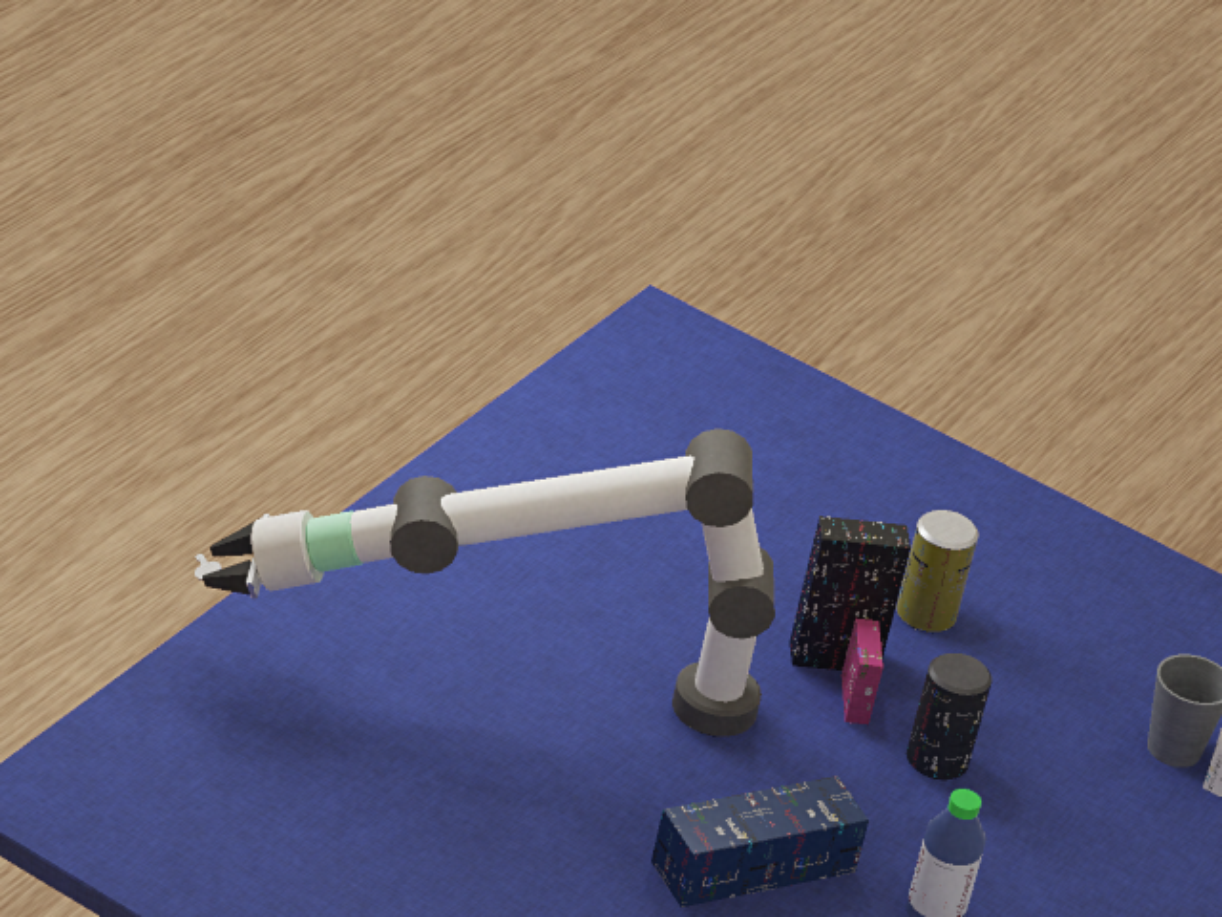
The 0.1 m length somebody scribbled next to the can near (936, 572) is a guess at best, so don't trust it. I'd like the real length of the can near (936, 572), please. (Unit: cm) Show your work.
Distance from the camera ~ 469.8 cm
Endpoints: (922, 631), (952, 512)
Size in the image = sqrt((952 - 922)**2 + (631 - 512)**2) = 123 px
Focal length ~ 4390 px
Actual size = distance from the camera * size in the image / focal length = 469.8 * 123 / 4390 = 13.2 cm
